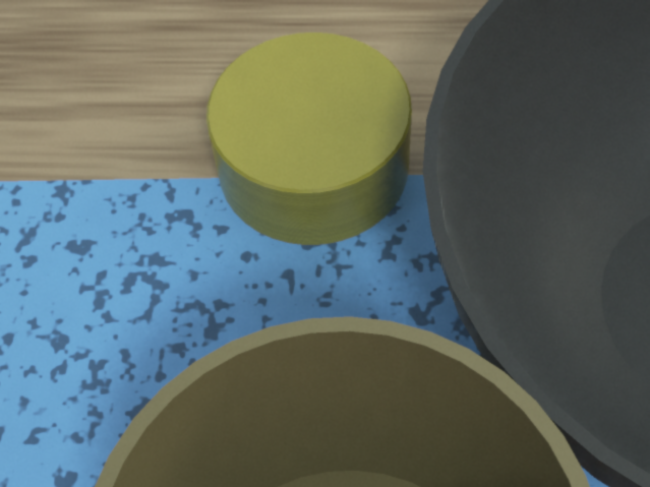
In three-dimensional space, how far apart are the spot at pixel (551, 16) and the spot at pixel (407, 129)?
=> 48 millimetres
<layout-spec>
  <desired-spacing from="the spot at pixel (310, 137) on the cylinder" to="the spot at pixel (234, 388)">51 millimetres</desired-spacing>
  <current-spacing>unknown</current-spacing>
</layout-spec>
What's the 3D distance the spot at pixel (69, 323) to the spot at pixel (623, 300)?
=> 153 millimetres
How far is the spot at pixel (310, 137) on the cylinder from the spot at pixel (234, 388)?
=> 101 millimetres
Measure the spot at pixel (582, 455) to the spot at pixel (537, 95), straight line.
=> 114 millimetres
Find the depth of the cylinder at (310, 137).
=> 275 millimetres
